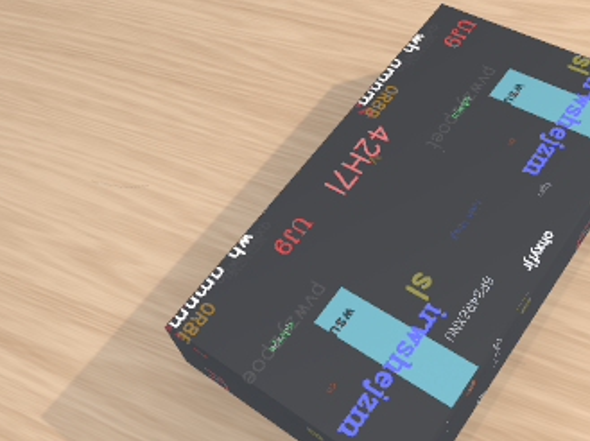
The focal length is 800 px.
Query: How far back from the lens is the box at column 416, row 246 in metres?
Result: 0.219 metres.
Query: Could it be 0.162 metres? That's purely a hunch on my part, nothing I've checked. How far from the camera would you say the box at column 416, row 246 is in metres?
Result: About 0.219 metres.
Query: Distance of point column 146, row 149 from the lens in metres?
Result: That's 0.286 metres.
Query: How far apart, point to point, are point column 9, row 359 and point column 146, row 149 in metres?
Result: It comes to 0.086 metres.
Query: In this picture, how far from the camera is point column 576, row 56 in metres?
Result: About 0.247 metres.
